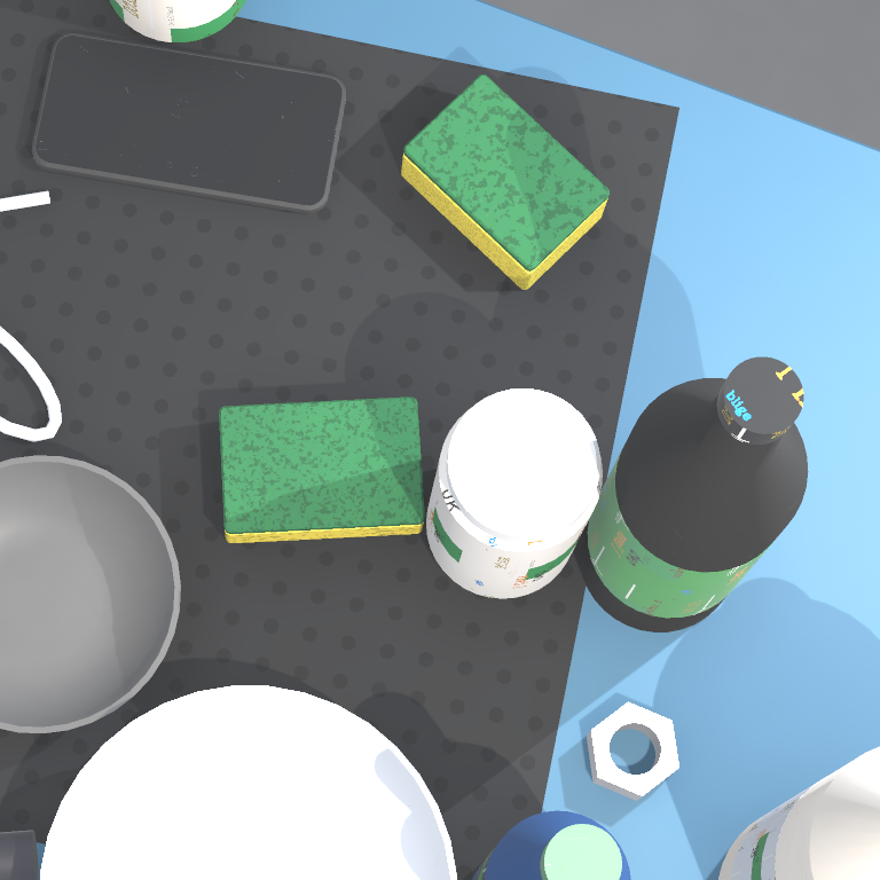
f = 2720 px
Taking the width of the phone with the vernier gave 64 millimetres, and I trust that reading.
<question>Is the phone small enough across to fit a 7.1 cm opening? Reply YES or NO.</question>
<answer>YES</answer>
